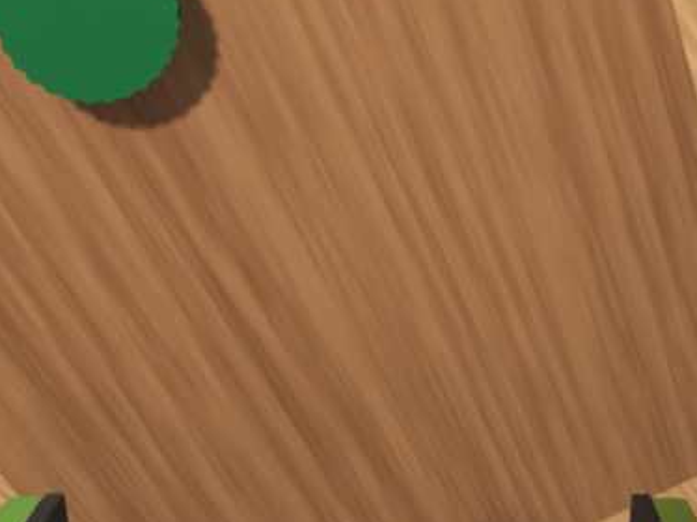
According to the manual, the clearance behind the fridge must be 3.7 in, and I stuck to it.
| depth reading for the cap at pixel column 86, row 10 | 9.4 in |
